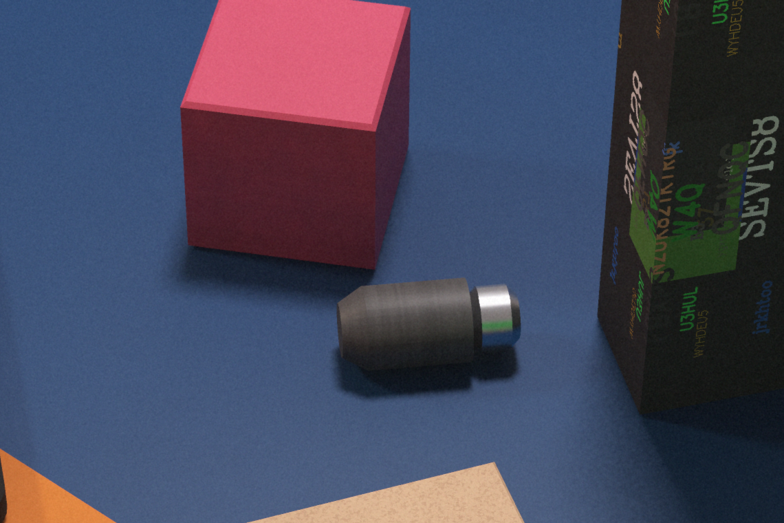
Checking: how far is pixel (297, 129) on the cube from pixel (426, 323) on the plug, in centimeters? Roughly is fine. 7
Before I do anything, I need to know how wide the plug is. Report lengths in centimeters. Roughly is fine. 2
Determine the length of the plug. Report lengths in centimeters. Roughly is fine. 5
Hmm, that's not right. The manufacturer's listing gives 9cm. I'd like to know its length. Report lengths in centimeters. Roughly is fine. 9
